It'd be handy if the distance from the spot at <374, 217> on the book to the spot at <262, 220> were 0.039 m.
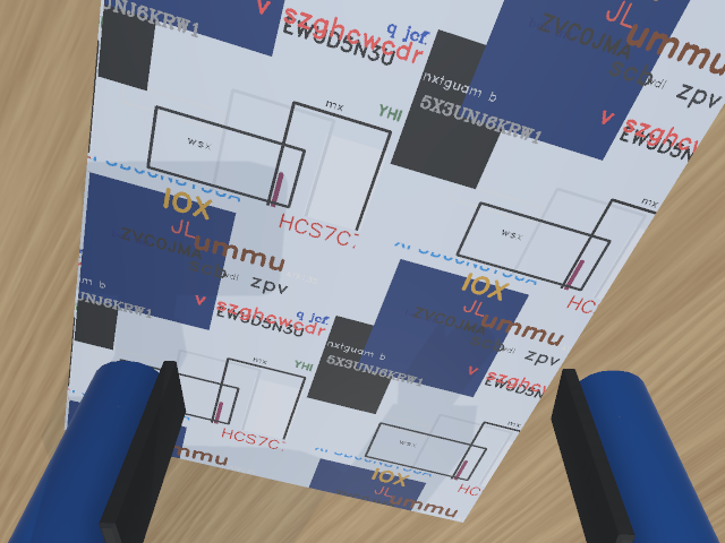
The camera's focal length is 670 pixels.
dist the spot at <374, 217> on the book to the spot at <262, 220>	0.028 m
